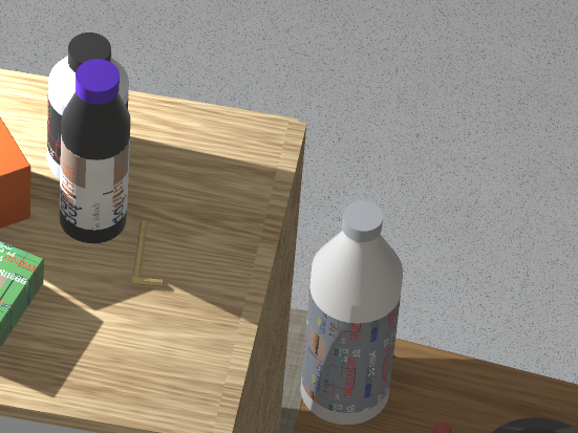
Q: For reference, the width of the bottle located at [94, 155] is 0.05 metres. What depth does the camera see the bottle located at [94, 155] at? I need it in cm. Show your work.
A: Actual span ≈ 5.0 cm (as stated)
Edge pixels: (61, 149), (128, 152)
Apparent span = √((128 - 61)² + (152 - 149)²) = 67 px
Focal length ≈ 4560 px
Distance = focal length · actual span / apparent span = 4560 · 5.0 / 67 = 340.3 cm
